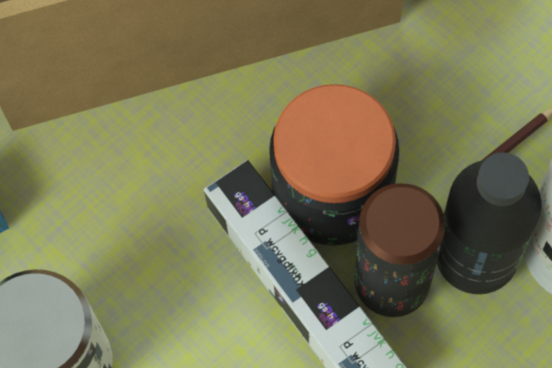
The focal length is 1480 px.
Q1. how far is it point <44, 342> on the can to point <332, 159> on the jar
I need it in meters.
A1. 0.22

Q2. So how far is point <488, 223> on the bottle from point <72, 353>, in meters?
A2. 0.27

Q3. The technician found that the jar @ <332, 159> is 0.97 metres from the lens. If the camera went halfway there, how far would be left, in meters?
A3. 0.485

